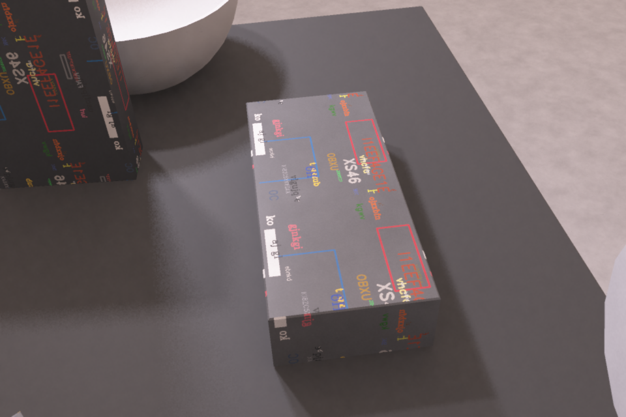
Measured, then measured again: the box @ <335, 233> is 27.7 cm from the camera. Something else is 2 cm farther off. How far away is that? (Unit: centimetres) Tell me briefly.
That would be 29.7 cm.
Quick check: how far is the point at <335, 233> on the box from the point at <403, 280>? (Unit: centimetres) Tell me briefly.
From the point at <335, 233> on the box to the point at <403, 280> it is 3.8 cm.
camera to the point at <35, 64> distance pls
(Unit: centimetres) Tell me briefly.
Seen from the camera, the point at <35, 64> lies at a depth of 30.5 cm.
